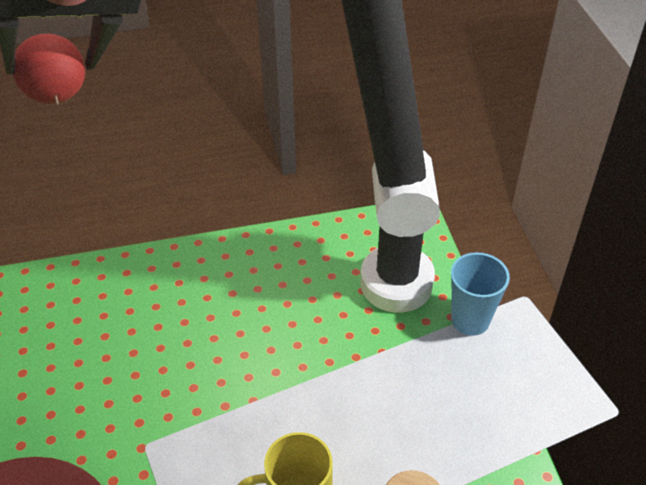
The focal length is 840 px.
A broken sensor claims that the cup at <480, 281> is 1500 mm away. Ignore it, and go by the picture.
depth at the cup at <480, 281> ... 1116 mm
